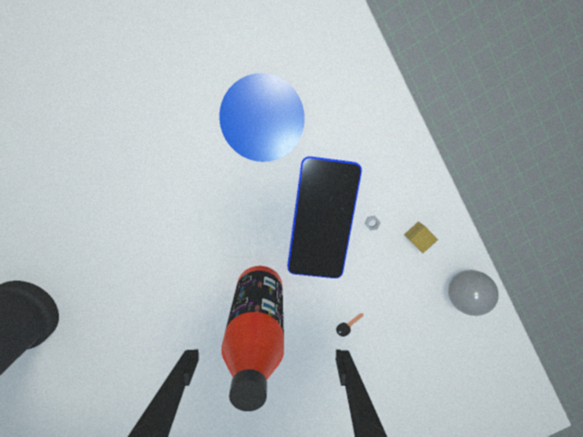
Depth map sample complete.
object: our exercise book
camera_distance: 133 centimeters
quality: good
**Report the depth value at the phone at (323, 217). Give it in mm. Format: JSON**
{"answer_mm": 425}

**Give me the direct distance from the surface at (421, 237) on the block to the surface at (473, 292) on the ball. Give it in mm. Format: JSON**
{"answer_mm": 88}

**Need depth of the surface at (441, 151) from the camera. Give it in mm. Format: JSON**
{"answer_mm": 1118}

